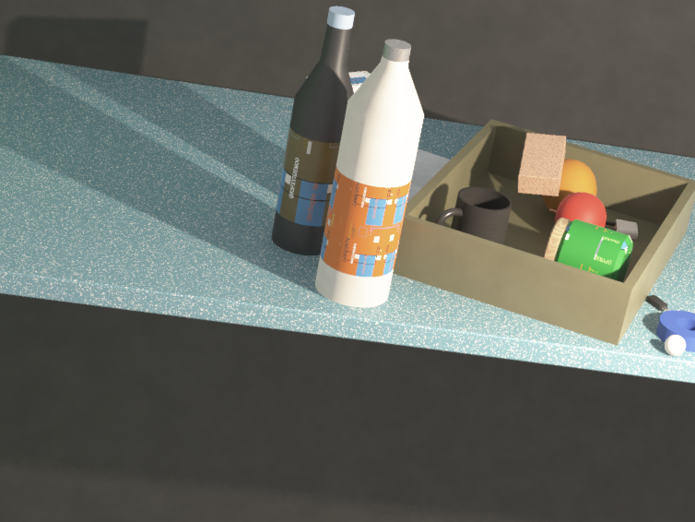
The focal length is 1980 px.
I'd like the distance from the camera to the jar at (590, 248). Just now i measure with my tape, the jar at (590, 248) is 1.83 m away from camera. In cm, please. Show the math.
Distance from the camera = 183.0 cm (your figure)
There's nothing to calculate: the depth is 183.0 cm.
